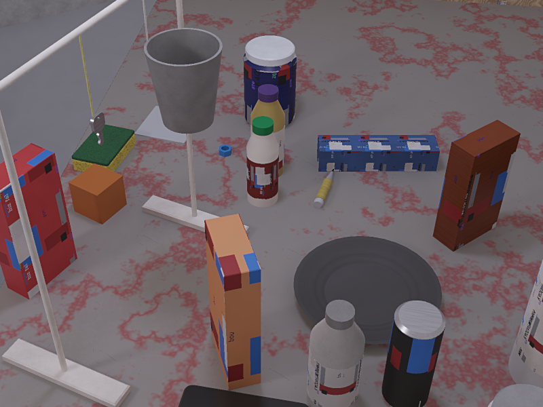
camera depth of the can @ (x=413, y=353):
79 centimeters
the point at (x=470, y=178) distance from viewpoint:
97 centimeters
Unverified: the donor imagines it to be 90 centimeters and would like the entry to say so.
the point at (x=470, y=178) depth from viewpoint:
97 centimeters
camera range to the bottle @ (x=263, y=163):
107 centimeters
